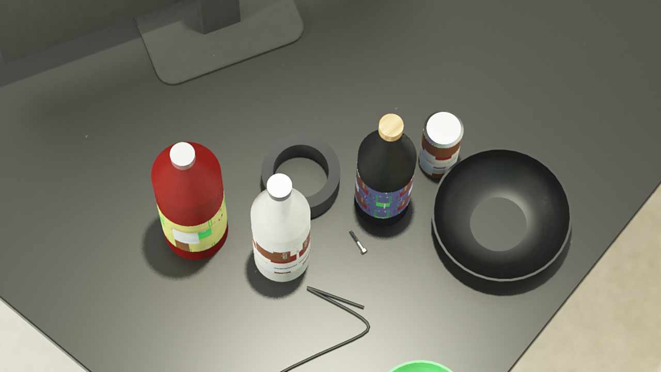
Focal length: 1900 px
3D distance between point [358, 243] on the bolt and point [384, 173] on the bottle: 0.2 m
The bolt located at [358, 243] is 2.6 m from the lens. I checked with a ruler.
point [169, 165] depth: 2.34 m
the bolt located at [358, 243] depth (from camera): 2.6 m
